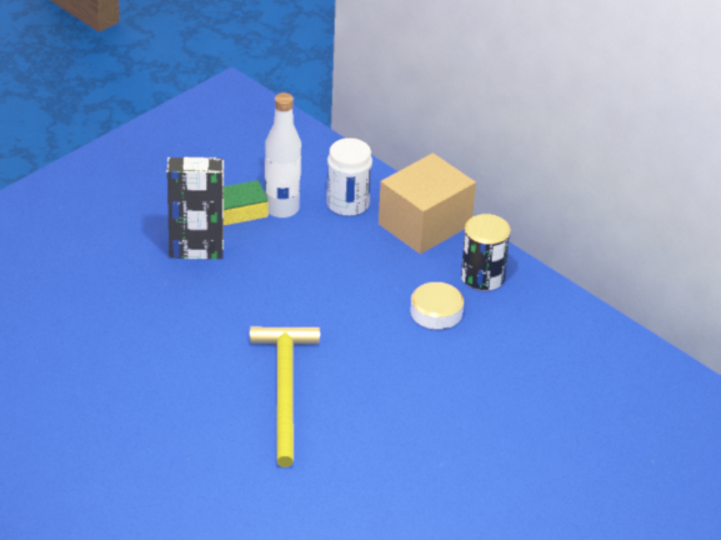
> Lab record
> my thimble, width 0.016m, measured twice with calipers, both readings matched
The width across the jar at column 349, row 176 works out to 0.07m.
